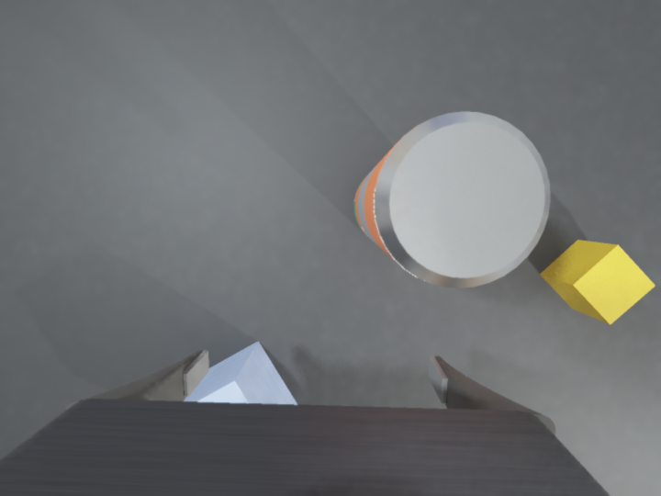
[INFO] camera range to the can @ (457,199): 10.1 centimeters
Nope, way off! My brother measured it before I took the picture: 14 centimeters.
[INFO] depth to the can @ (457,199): 14 centimeters
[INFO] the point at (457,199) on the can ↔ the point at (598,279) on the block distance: 22.3 centimeters
